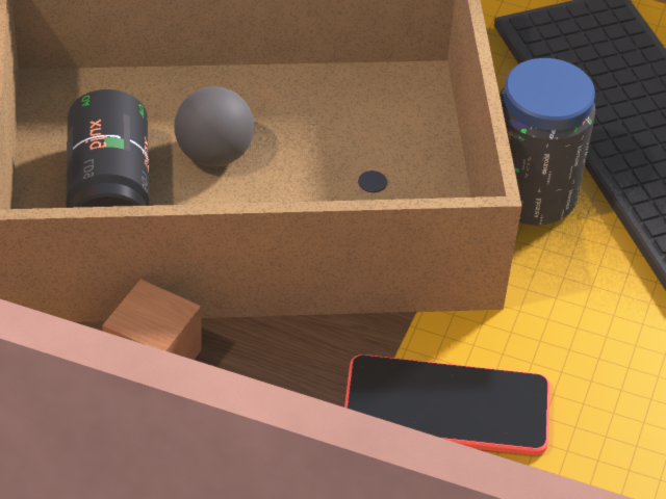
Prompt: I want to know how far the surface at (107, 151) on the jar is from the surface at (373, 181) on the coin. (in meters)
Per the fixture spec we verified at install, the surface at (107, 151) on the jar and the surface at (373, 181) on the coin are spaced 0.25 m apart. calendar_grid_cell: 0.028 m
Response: 0.25 m, going by the figure you gave.

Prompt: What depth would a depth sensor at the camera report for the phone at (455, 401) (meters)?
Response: The depth is 1.58 m.

